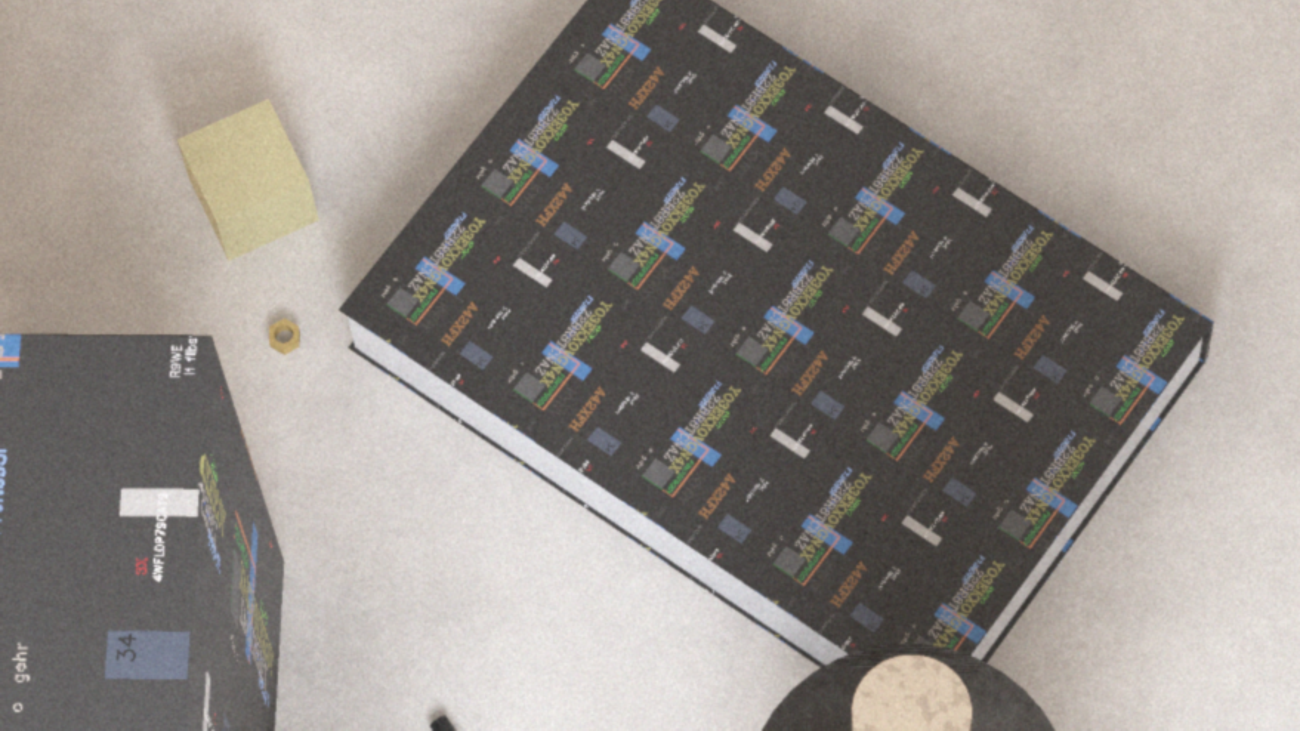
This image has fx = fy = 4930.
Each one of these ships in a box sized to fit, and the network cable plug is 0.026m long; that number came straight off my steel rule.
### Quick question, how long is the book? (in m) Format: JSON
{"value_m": 0.23}

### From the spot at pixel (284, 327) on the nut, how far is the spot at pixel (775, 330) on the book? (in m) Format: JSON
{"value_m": 0.16}

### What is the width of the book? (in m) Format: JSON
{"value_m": 0.16}

